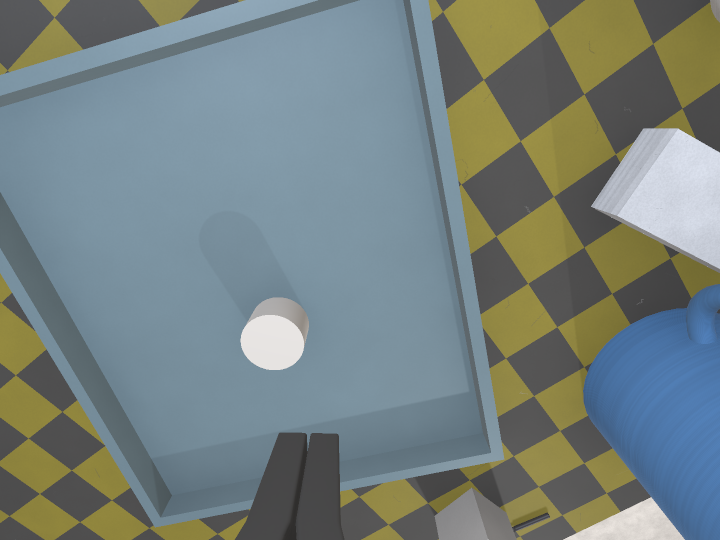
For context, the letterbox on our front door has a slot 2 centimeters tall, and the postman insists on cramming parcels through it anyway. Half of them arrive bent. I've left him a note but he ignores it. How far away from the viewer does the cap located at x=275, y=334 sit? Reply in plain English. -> That's 18.2 centimeters.
